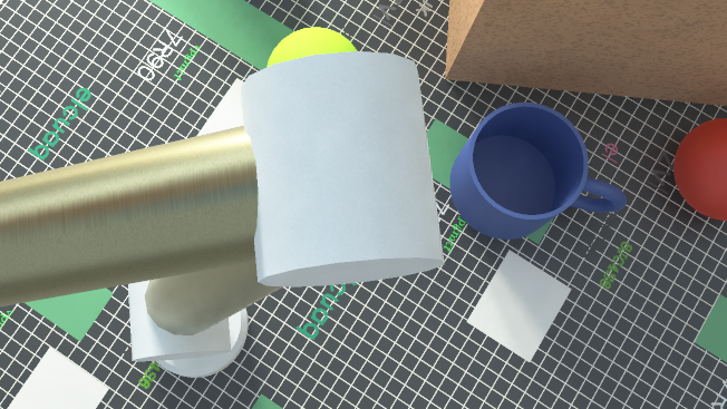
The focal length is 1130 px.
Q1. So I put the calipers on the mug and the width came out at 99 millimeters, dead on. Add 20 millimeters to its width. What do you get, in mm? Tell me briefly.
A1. That comes to 119 millimeters.

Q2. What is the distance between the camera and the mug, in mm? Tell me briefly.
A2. 828 millimeters.

